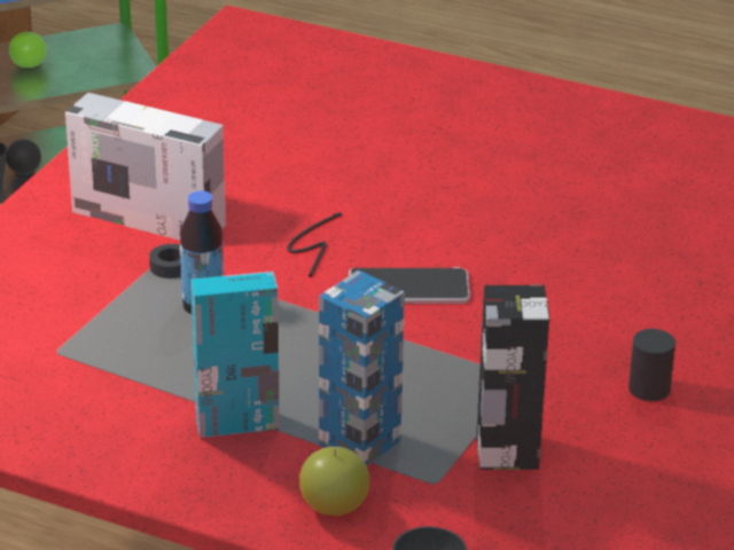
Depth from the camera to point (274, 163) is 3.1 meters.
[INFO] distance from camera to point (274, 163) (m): 3.1
